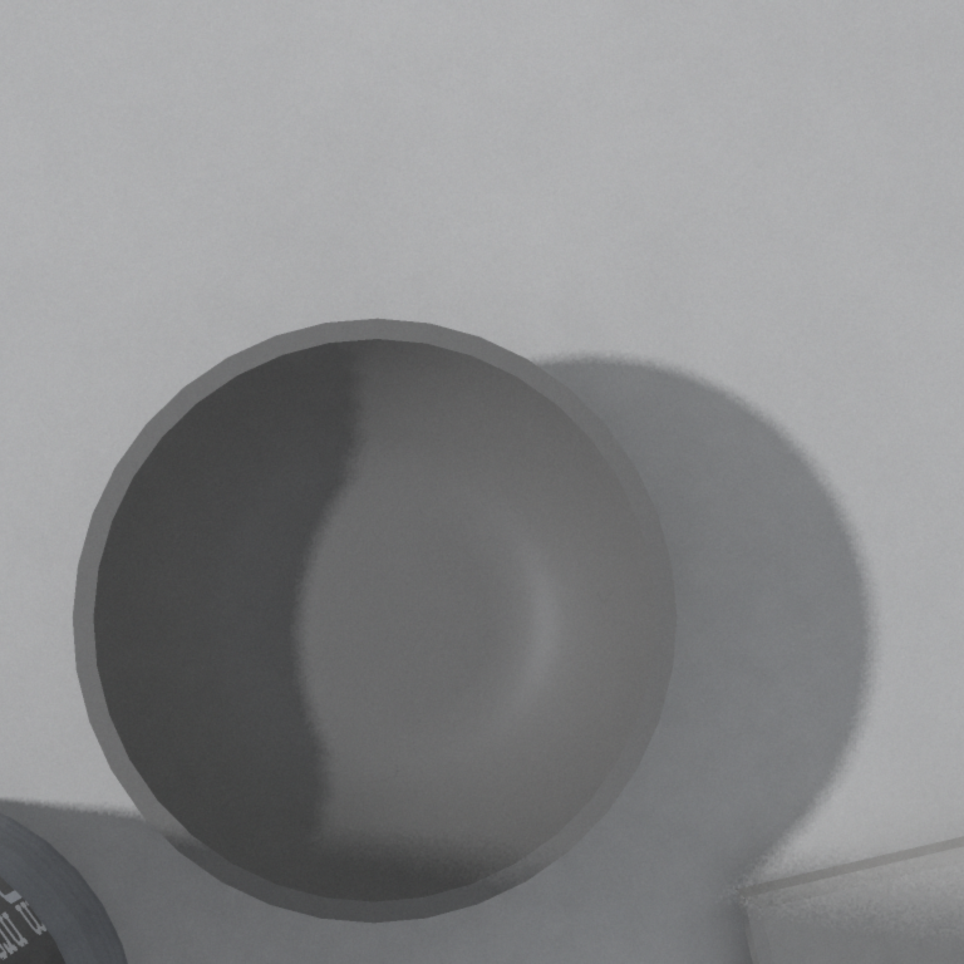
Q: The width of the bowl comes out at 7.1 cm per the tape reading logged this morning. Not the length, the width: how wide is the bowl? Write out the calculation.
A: Physical size = 7.1 cm (from the question)
Answer: 7.1 cm
